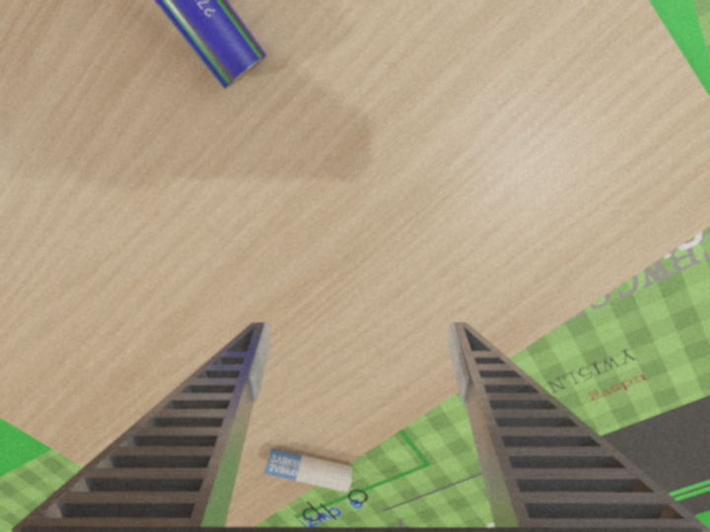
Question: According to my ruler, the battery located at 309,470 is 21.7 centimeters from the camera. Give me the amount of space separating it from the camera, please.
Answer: 21.7 centimeters

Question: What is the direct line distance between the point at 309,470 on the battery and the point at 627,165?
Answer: about 17.8 centimeters

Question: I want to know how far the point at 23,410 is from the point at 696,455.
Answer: about 30.8 centimeters

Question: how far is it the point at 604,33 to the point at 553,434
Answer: about 12.3 centimeters

